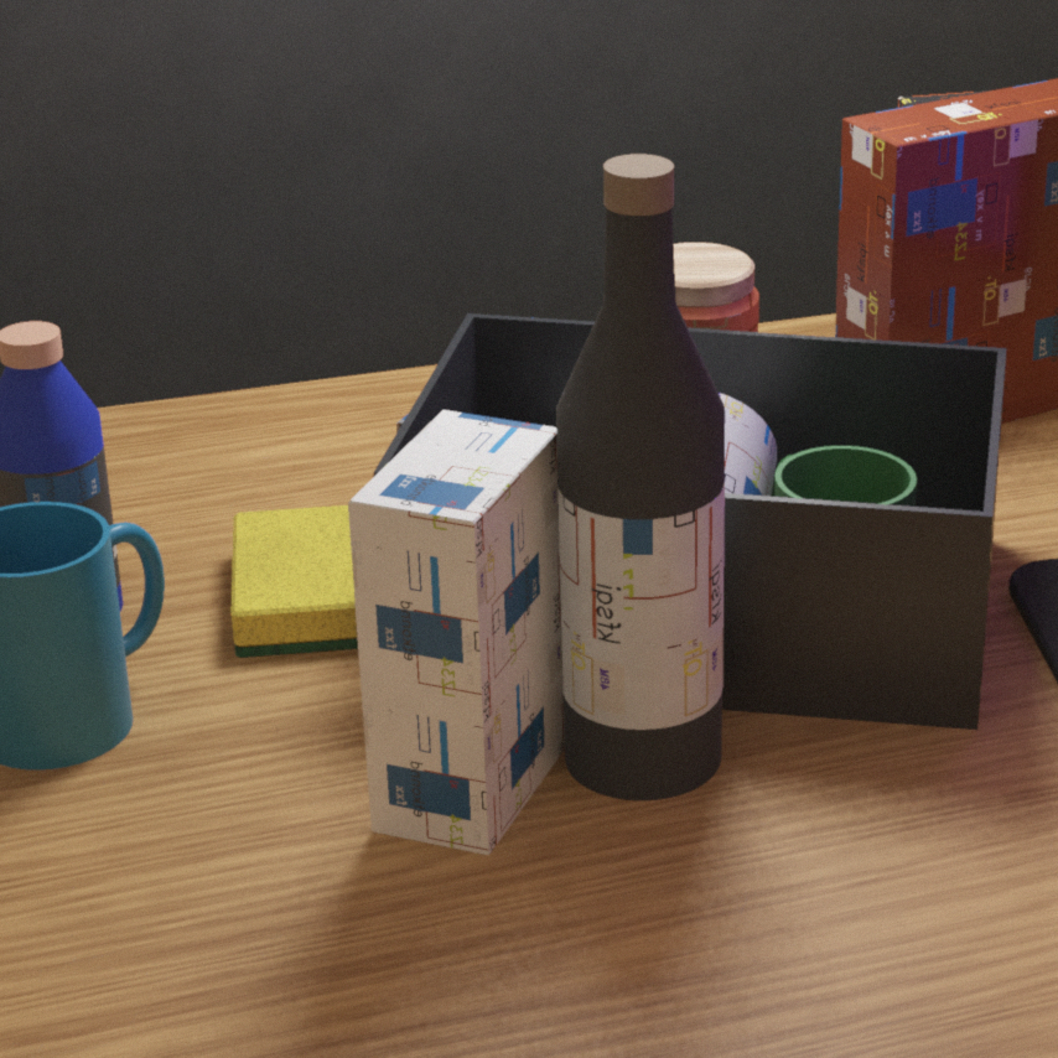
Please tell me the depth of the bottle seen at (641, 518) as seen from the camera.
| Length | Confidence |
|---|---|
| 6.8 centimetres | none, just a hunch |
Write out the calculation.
Actual size ≈ 30.6 cm
Edge pixels: (640, 154), (640, 800)
Size in the image = 800 − 154 = 646 px
Focal length ≈ 2410 px
Distance from the camera = focal length × actual size ÷ size in the image = 2410 × 30.6 ÷ 646 = 114.2 cm
